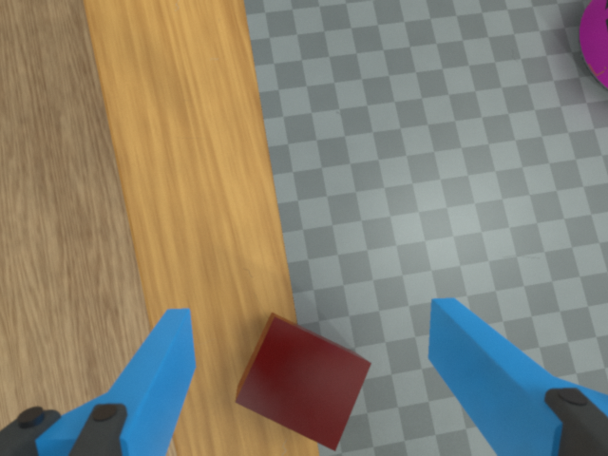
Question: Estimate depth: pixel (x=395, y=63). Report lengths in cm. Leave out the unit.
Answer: 24.1

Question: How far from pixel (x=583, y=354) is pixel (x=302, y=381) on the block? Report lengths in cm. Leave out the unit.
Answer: 16.8

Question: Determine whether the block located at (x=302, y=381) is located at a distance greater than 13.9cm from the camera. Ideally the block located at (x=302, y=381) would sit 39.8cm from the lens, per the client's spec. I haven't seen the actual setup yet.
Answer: yes

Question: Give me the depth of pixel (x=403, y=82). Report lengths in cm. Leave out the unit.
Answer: 24

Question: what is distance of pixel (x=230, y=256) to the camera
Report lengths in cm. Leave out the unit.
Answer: 21

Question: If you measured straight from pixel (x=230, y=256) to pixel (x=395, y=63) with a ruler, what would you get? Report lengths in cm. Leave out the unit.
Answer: 15.9

